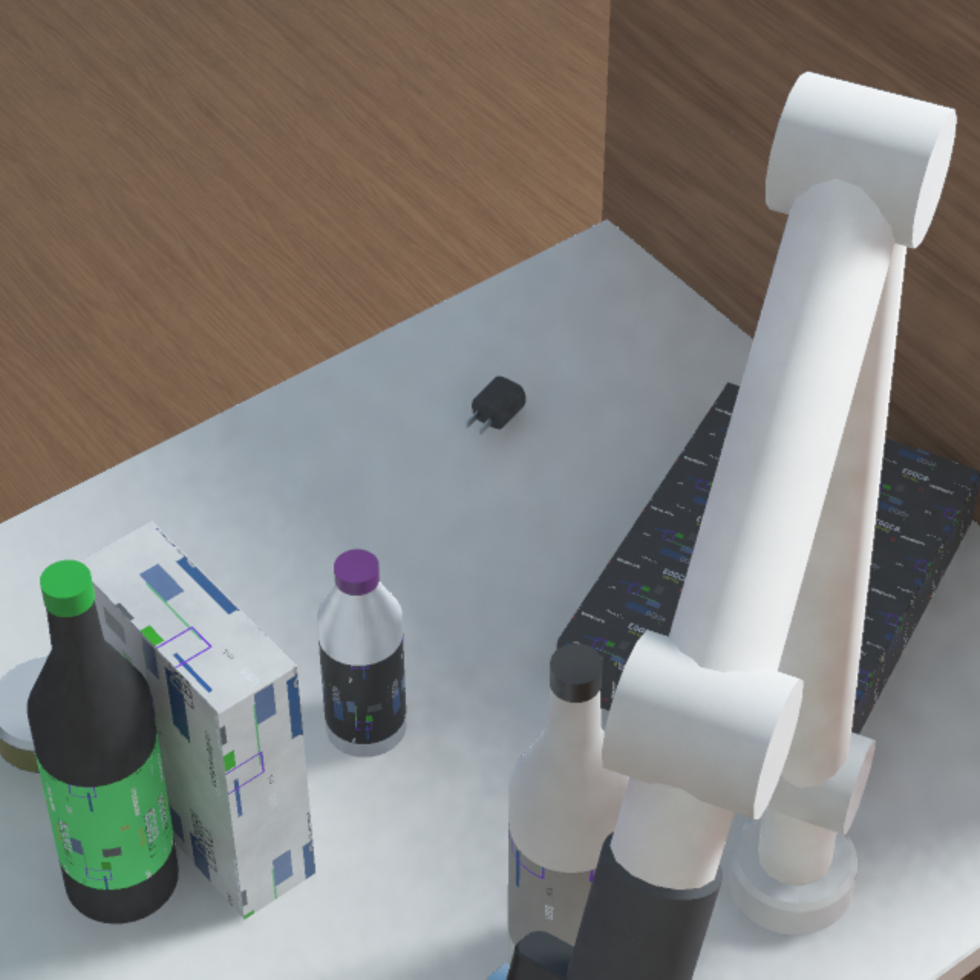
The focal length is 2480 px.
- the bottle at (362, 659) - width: 0.06 m
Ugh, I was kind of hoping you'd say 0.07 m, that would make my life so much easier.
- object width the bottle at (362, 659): 0.06 m
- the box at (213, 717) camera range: 1.49 m
